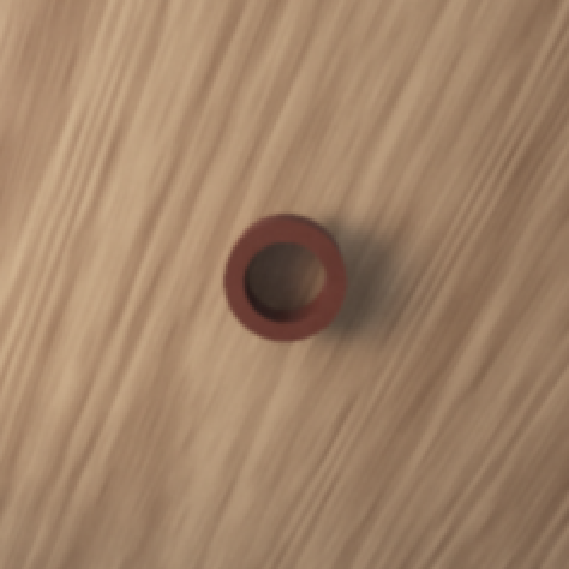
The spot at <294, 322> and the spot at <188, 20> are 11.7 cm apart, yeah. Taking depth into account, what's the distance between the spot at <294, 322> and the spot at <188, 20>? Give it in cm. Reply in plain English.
According to the information above, 11.7 cm.
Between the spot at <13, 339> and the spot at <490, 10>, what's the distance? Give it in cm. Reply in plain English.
22.7 cm
